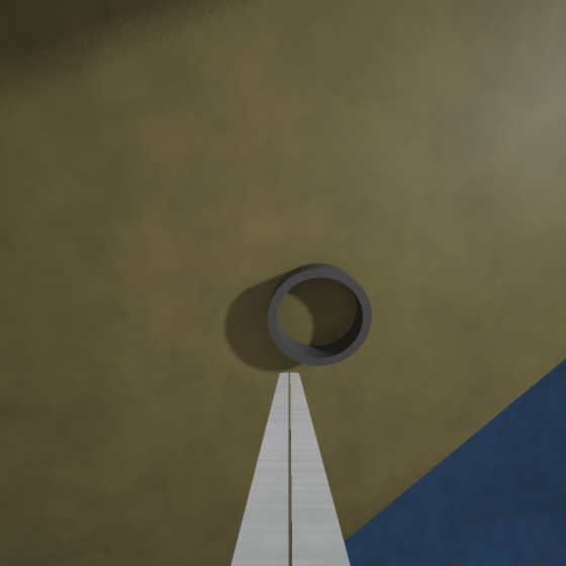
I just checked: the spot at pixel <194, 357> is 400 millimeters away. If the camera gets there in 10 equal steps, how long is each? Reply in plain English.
It works out to 40 millimeters.
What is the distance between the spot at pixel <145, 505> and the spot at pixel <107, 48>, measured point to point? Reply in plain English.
From the spot at pixel <145, 505> to the spot at pixel <107, 48> it is 642 millimeters.
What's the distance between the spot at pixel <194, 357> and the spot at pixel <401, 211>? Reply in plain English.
The direct distance between the spot at pixel <194, 357> and the spot at pixel <401, 211> works out to 333 millimeters.
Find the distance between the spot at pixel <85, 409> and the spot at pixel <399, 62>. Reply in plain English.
Taking depth into account, the spot at pixel <85, 409> and the spot at pixel <399, 62> are 609 millimeters apart.
